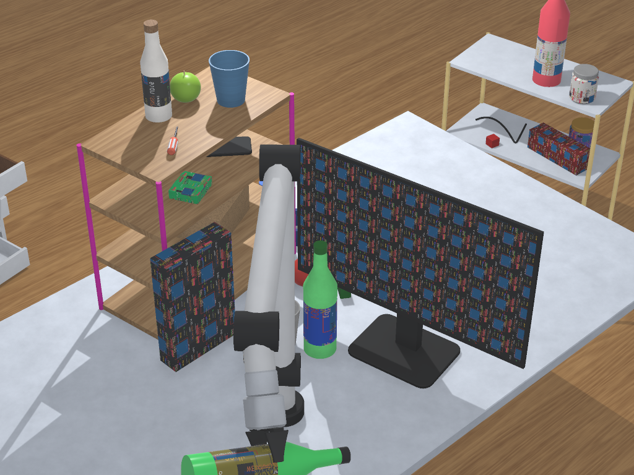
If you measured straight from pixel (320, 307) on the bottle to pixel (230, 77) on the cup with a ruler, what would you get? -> ~2 feet
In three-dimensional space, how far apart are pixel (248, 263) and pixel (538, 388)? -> About 4 feet.
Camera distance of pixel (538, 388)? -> Around 13 feet.
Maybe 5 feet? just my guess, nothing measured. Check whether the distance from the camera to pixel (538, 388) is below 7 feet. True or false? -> False.
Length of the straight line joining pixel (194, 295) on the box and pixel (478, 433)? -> The distance is about 5 feet.
